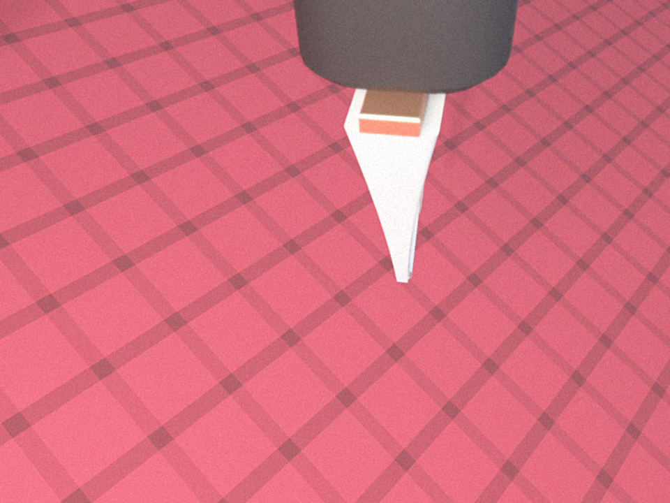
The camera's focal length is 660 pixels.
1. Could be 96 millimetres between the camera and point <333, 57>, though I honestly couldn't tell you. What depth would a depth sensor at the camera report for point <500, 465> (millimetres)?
360 millimetres
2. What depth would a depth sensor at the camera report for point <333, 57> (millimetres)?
165 millimetres
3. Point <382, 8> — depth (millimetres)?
151 millimetres
